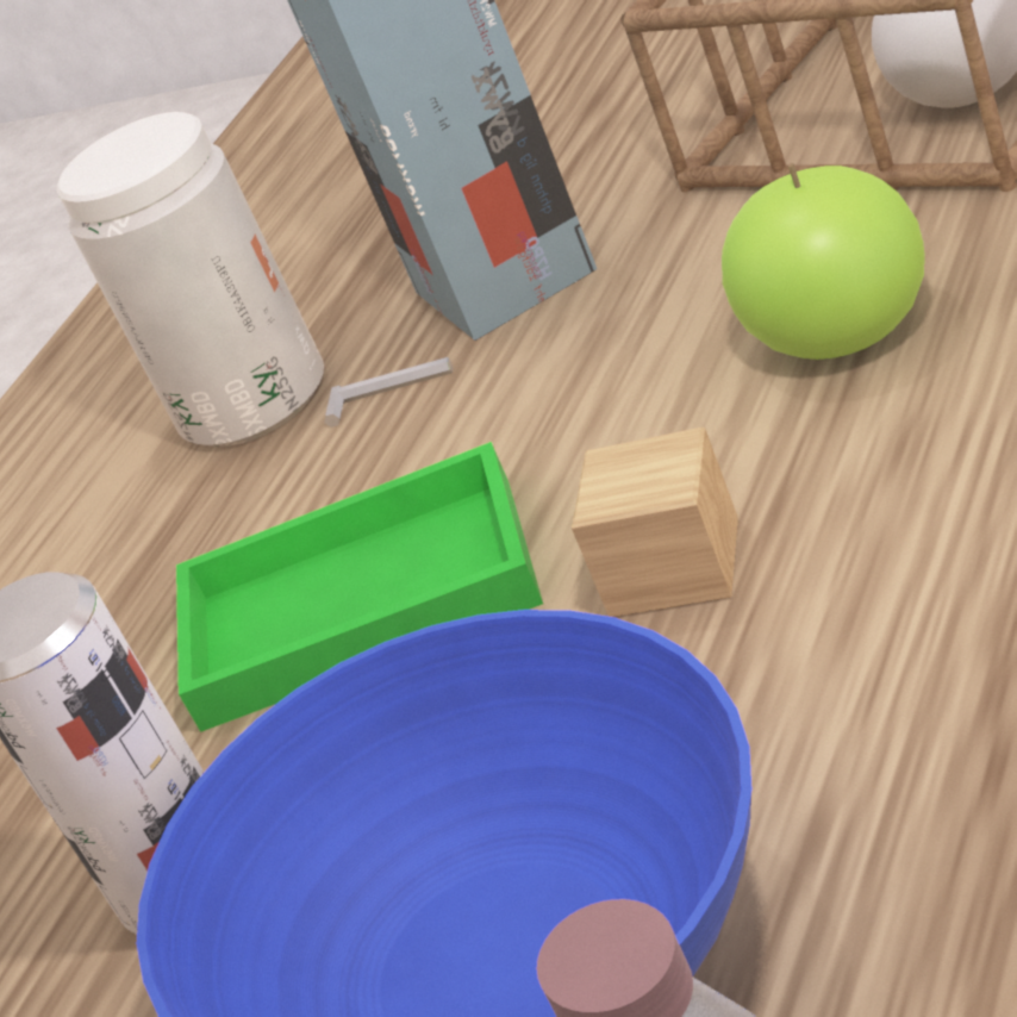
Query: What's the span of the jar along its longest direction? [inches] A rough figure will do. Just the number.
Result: 6
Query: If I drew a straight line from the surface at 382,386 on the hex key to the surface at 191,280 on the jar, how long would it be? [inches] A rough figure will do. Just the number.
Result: 4
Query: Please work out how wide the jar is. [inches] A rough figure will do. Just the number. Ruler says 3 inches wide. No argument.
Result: 3
